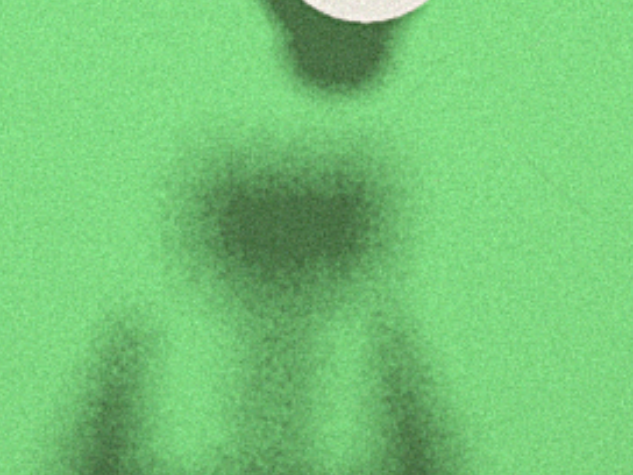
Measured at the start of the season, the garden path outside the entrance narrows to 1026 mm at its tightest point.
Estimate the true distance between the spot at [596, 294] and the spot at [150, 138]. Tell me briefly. The distance is about 149 mm.
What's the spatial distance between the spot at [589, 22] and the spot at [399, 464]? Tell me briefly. Just about 178 mm.
